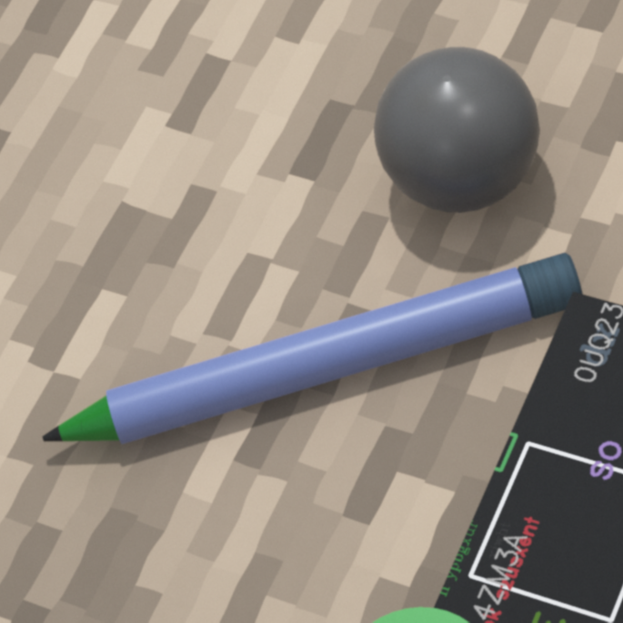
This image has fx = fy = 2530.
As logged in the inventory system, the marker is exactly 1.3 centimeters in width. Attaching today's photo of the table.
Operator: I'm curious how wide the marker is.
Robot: 1.3 centimeters
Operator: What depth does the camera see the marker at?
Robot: 59.2 centimeters
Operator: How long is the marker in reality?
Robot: 13.1 centimeters
